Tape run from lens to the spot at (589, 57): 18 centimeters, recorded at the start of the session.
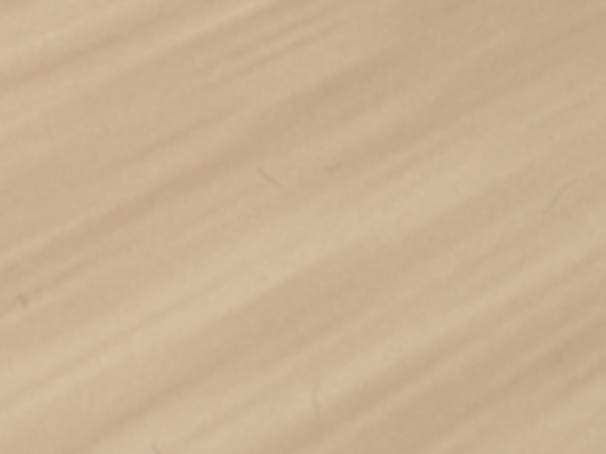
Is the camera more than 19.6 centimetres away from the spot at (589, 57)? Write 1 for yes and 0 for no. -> 0
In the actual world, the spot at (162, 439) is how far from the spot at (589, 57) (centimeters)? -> 9.2
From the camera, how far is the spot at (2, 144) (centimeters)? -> 15.2
